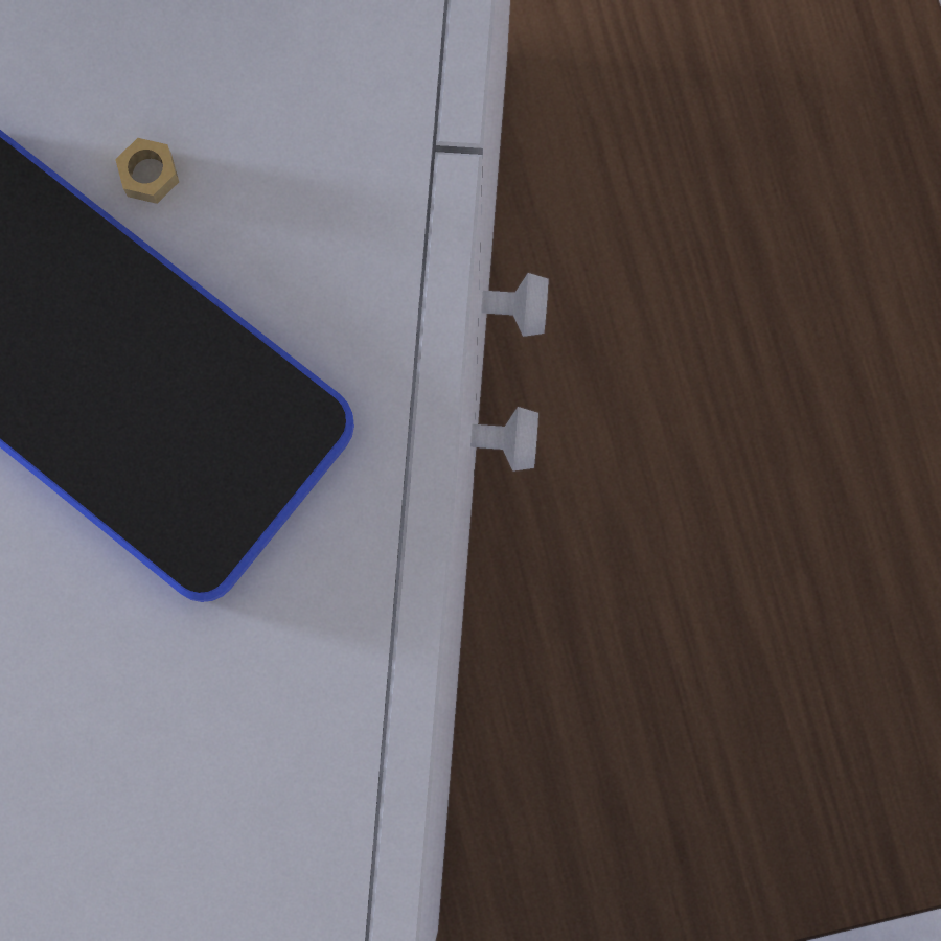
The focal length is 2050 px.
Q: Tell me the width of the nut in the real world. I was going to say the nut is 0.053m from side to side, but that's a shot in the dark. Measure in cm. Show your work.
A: Depth ≈ 60.2 cm
Edges: (120, 178), (173, 163)
Size in pixels = sqrt((173 - 120)^2 + (178 - 163)^2) = 55 px
Actual size = depth * size in pixels / focal length = 60.2 * 55 / 2050 = 1.6 cm
